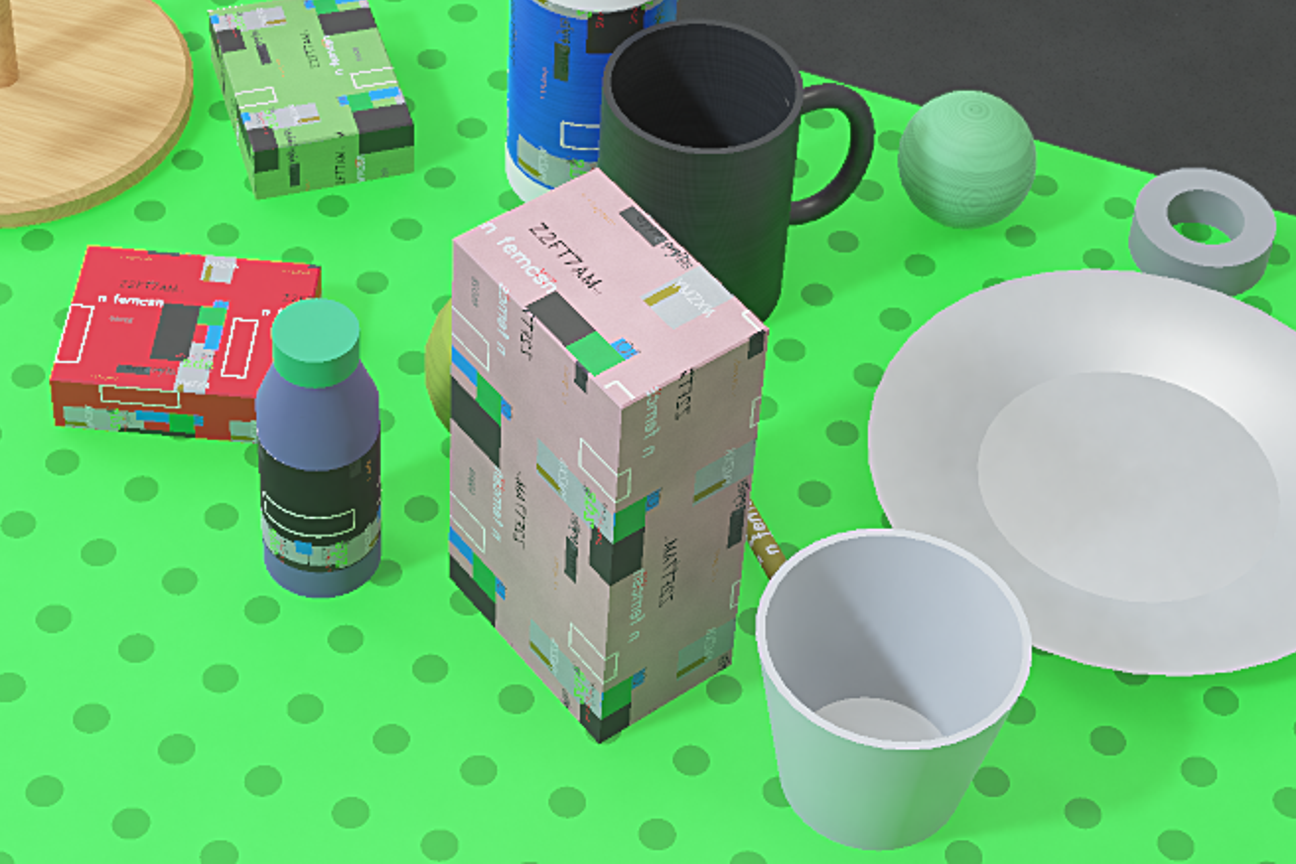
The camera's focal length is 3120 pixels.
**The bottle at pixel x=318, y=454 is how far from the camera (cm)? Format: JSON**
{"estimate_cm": 107.6}

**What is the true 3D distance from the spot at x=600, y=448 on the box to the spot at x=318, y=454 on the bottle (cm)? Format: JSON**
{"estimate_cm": 12.9}

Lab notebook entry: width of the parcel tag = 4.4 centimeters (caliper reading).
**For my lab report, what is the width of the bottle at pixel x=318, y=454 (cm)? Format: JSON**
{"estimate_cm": 4.2}

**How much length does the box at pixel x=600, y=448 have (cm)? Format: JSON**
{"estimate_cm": 20}

